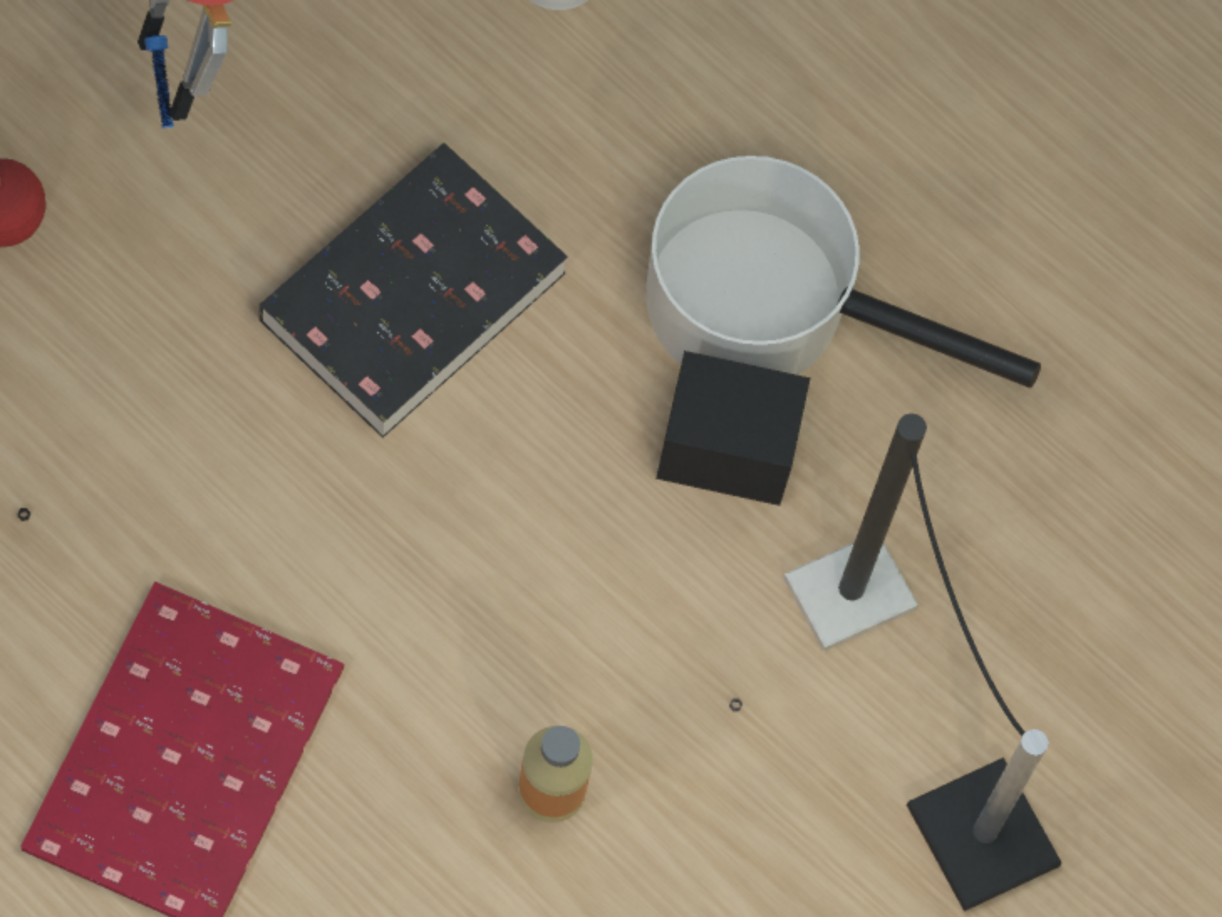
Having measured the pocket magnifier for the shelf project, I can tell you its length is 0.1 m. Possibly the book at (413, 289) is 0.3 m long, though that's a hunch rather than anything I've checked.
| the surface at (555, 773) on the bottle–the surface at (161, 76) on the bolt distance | 0.7 m |
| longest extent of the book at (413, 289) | 0.2 m |
